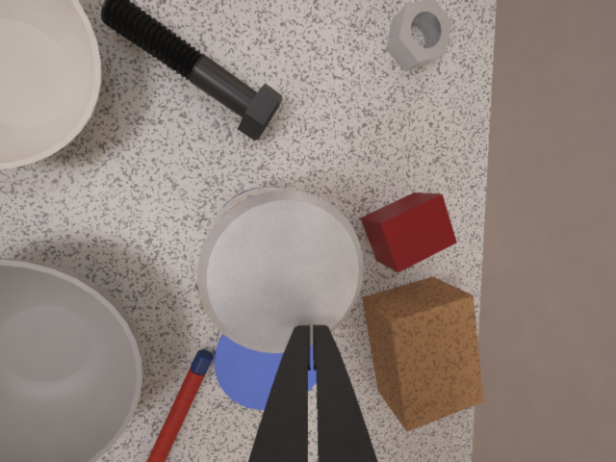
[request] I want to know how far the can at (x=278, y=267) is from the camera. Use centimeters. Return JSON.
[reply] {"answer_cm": 13.6}
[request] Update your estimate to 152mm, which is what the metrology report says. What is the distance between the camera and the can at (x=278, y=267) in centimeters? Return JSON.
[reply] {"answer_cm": 15.2}
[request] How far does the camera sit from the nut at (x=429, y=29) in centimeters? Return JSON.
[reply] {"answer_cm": 27}
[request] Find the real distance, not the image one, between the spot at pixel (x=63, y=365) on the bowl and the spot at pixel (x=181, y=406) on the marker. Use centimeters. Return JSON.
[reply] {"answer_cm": 9.5}
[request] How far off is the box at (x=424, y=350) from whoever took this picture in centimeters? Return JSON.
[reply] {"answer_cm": 26}
